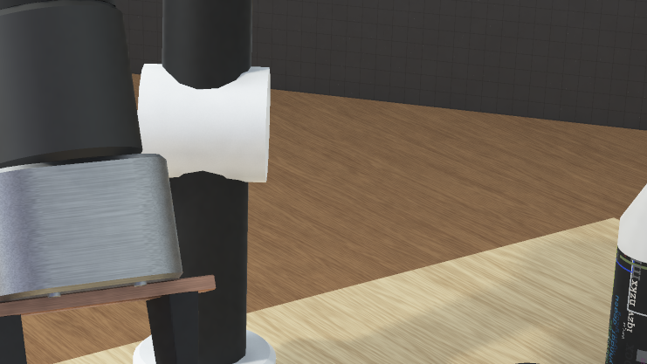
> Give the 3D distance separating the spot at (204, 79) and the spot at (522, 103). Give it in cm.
Roughly 295cm.
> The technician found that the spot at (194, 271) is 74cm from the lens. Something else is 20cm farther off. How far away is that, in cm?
94cm.
